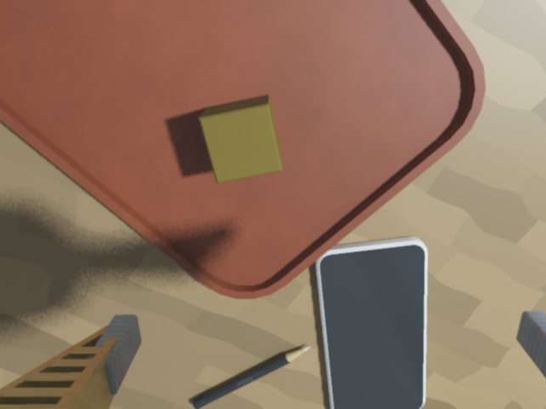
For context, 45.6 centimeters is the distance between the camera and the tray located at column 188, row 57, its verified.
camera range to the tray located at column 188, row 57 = 45.6 centimeters.
